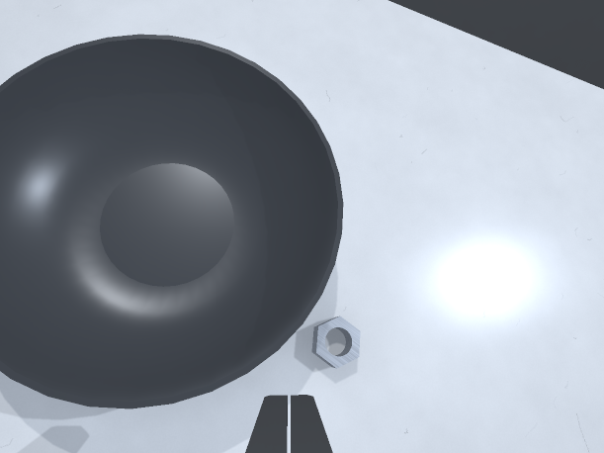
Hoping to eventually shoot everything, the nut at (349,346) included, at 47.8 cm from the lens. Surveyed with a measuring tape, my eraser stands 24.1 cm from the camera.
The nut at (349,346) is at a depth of 22.7 cm.
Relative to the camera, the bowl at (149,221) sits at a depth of 23.4 cm.
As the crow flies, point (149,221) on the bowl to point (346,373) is 15.3 cm.
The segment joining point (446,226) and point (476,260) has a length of 3.2 cm.
